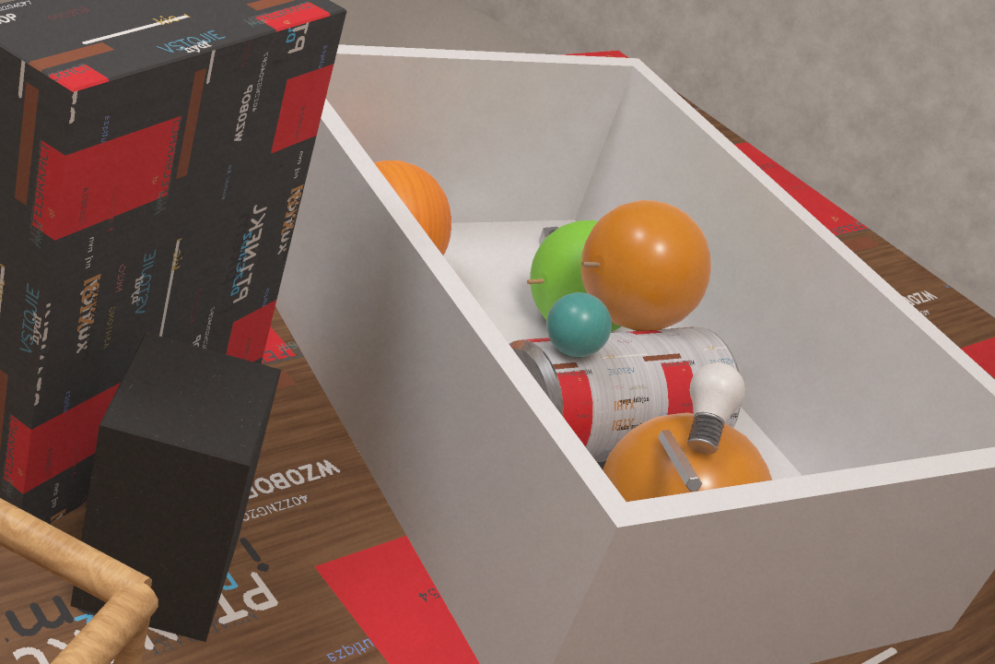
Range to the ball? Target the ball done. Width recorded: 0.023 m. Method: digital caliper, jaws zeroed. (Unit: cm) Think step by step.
Physical span = 2.3 cm (as stated)
Endpoints: (546, 324), (611, 324)
Span in the image = 611 - 546 = 65 px
Focal length: about 1340 px
Depth = focal length * physical span / span in the image = 1340 * 2.3 / 65 = 47.4 cm
